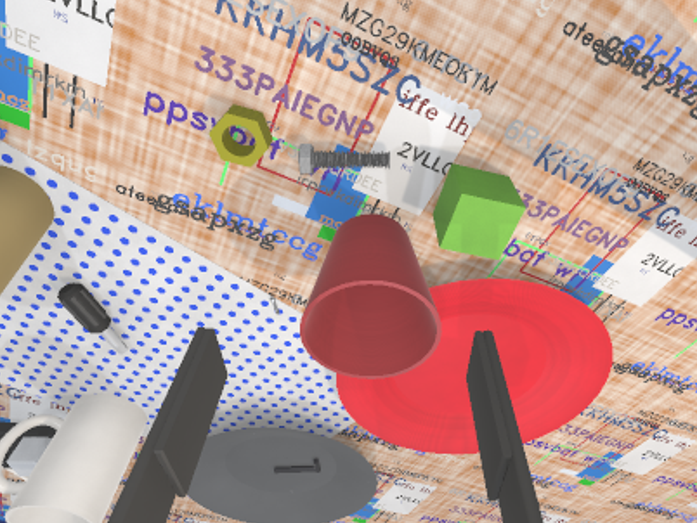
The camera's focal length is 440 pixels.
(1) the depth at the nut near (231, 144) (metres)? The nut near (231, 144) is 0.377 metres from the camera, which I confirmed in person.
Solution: 0.377 metres from the camera.
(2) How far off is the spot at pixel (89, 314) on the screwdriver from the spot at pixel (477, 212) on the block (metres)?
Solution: Straight line: 0.413 metres.
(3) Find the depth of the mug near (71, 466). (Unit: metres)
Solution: That's 0.541 metres.
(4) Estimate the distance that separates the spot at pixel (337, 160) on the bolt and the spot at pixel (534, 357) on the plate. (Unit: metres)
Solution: I get 0.351 metres.
